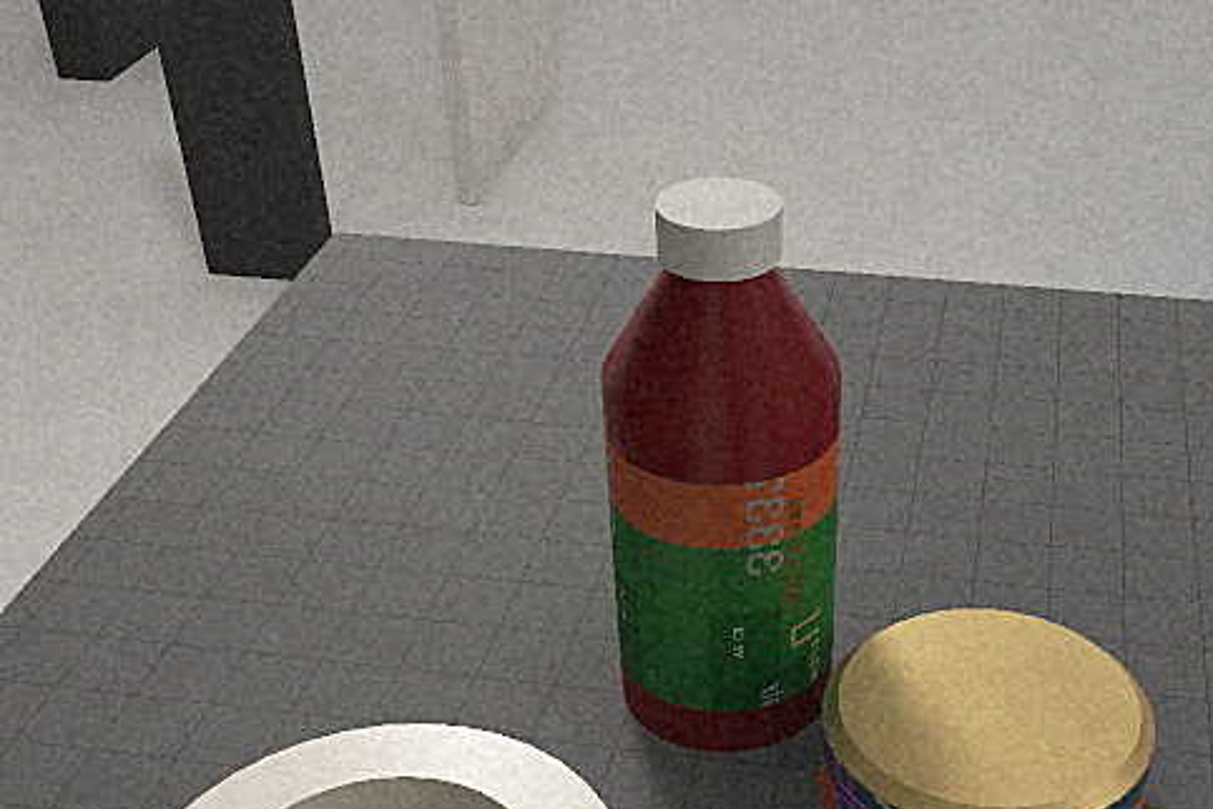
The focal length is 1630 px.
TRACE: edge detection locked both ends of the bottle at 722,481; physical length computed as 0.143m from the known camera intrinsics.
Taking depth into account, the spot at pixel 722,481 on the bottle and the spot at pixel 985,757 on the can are 0.087m apart.
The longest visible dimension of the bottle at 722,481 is 0.143m.
